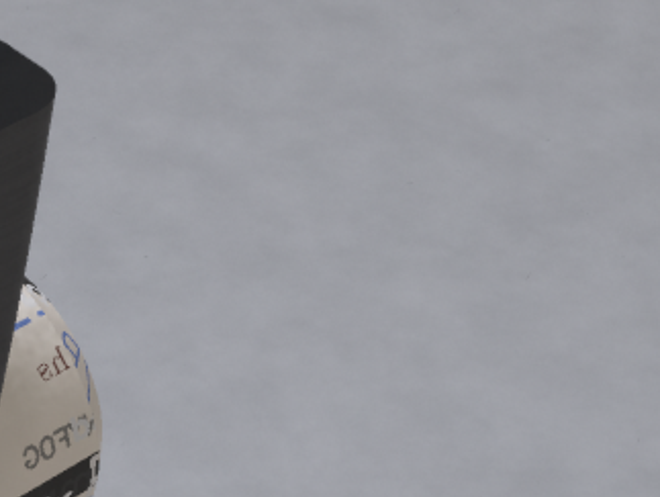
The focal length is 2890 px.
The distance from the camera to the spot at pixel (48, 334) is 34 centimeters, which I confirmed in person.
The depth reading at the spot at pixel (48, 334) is 34 centimeters.
